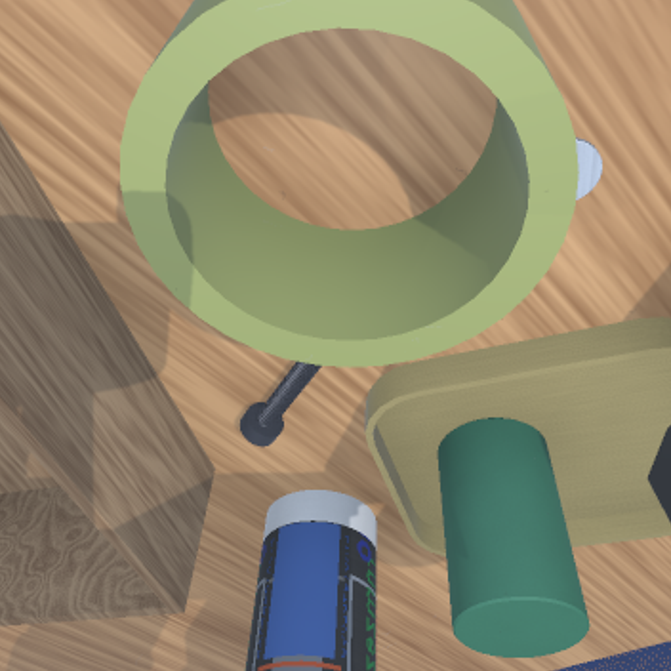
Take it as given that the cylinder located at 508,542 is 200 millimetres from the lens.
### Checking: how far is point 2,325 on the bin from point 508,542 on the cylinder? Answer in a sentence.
Taking depth into account, point 2,325 on the bin and point 508,542 on the cylinder are 149 millimetres apart.

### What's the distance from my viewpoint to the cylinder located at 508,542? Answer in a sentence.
The z-distance from the camera to the cylinder located at 508,542 is 200 millimetres.

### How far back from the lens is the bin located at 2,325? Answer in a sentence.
The distance between the lens and the bin located at 2,325 is 159 millimetres.

